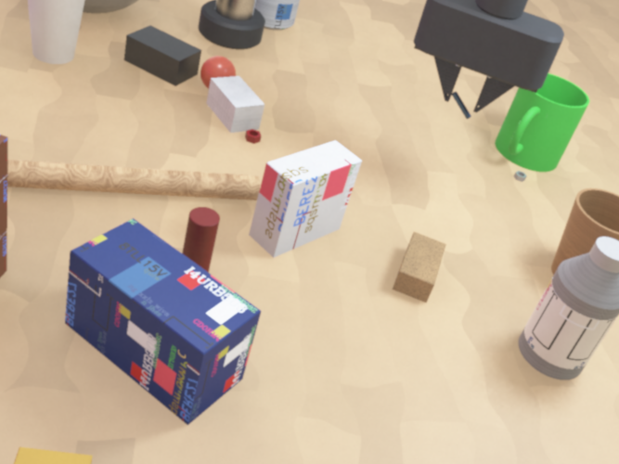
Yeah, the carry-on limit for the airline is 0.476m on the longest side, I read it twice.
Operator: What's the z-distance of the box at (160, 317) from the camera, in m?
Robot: 0.533m
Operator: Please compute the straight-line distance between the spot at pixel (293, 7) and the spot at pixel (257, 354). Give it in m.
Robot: 0.63m
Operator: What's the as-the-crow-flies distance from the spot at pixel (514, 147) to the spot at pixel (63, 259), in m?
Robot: 0.542m
